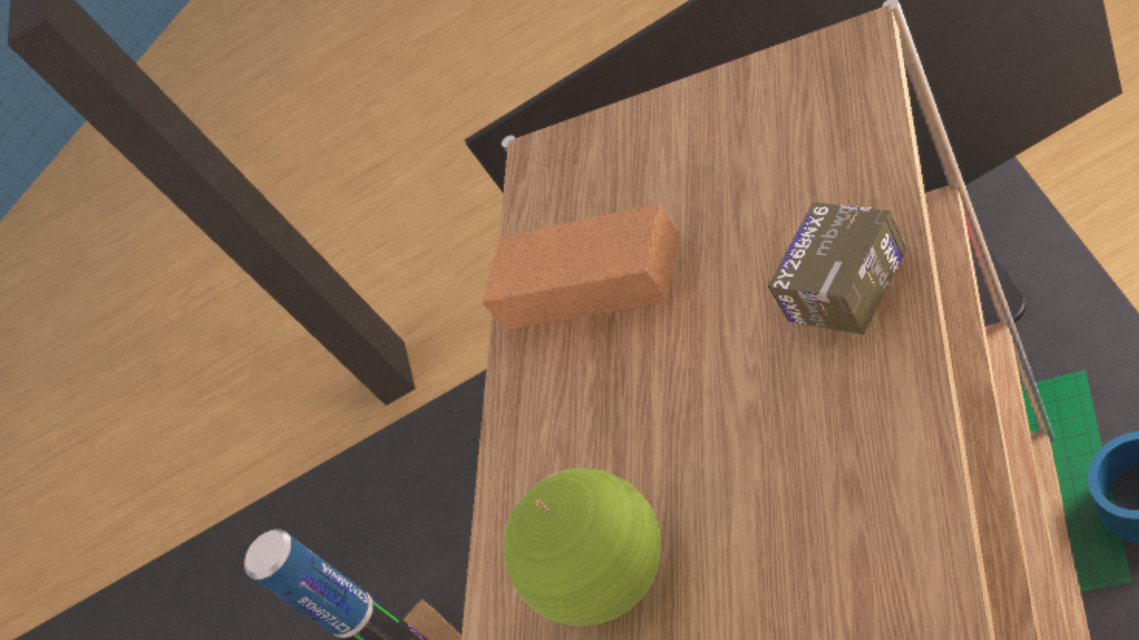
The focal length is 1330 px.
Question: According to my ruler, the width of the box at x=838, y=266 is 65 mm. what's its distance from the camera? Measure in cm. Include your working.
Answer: Physical size ≈ 6.5 cm, as given
Edge pixels: (792, 242), (886, 289)
Size in the image = sqrt((886 - 792)^2 + (289 - 242)^2) = 105 px
Depth = focal length * physical size / size in the image = 1330 * 6.5 / 105 = 82.3 cm
